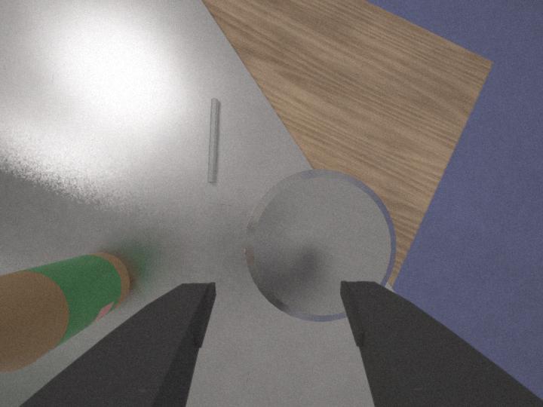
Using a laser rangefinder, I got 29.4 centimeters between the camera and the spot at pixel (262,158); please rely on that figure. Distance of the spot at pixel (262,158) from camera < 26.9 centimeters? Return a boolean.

False

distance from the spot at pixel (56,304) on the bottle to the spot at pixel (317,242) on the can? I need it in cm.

It comes to 15.9 centimeters.

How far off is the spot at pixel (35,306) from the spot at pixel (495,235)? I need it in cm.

I get 162.2 centimeters.

